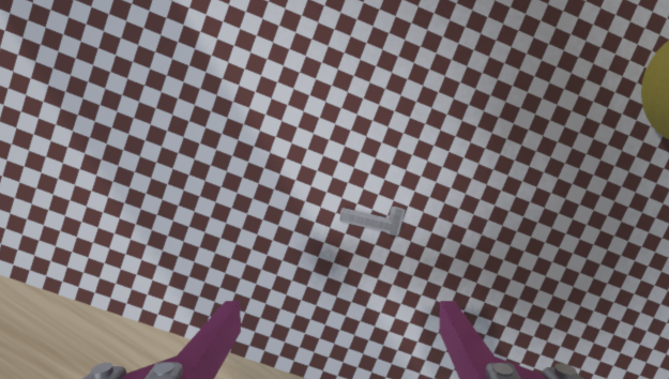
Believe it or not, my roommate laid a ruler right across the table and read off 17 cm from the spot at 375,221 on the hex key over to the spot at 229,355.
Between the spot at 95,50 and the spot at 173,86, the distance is 6 cm.
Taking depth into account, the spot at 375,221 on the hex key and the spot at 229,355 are 17 cm apart.
